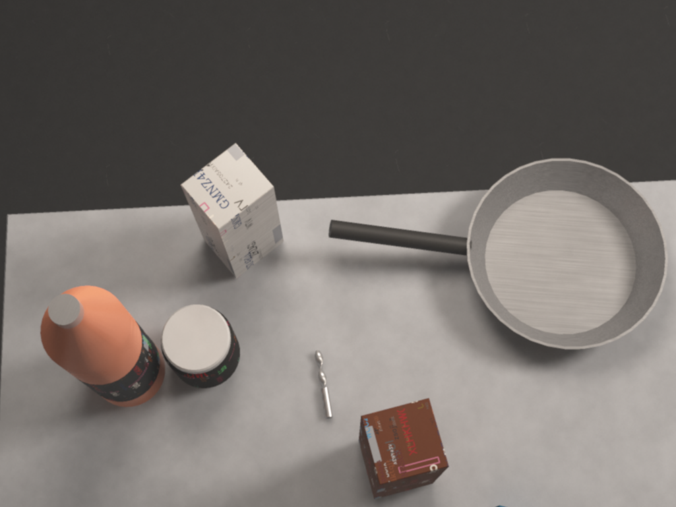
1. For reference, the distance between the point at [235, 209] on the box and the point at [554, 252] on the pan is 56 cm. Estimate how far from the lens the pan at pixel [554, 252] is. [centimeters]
174.2
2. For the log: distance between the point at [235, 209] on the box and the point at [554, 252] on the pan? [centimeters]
56
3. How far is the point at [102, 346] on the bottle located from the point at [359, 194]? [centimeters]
150
